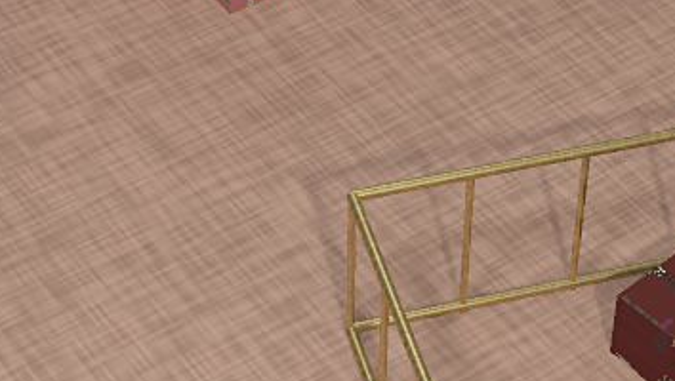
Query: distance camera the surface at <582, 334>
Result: 990 mm.
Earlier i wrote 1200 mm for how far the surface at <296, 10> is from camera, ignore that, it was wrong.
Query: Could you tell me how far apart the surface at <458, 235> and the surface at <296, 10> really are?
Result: 166 mm.
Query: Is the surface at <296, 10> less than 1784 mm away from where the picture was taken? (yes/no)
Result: Yes.
